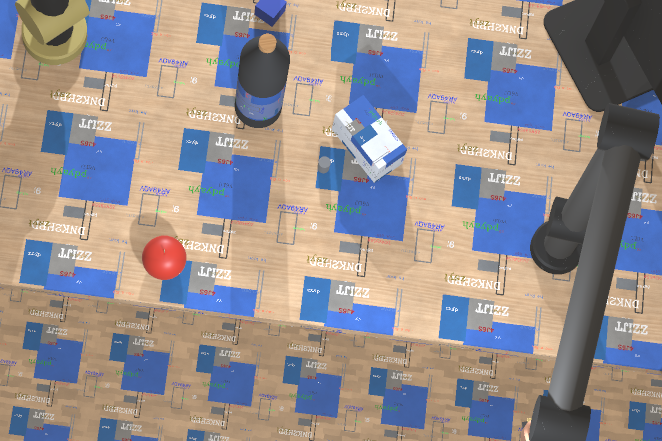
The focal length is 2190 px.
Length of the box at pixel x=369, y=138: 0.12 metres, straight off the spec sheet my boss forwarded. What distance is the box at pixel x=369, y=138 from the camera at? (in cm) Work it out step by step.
Actual size ≈ 12.0 cm (your figure)
Endpoints: (344, 108), (393, 168)
Size in the image = √((393 − 344)² + (168 − 108)²) = 77 px
Distance = focal length × actual size / size in the image = 2190 × 12.0 / 77 = 341.3 cm
